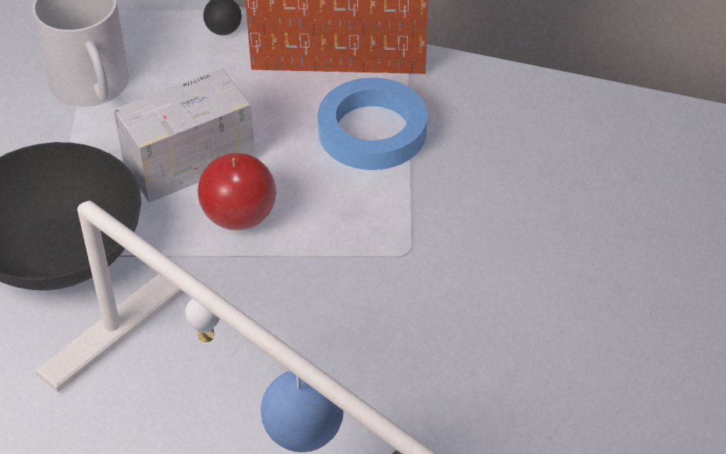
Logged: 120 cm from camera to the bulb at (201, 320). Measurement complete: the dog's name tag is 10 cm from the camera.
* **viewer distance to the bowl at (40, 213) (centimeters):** 148
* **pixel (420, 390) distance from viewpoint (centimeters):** 133.9
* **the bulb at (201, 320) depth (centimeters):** 120
